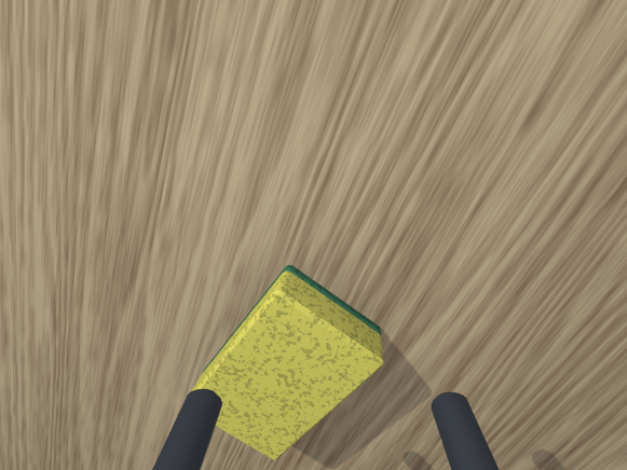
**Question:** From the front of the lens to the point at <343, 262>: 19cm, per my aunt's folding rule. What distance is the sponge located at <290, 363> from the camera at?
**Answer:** Approximately 18.1cm.

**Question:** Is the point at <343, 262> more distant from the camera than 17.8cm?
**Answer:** Yes.

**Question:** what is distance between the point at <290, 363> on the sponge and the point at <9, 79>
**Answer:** Approximately 21.8cm.

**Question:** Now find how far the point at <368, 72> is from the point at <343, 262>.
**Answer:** Approximately 10.2cm.

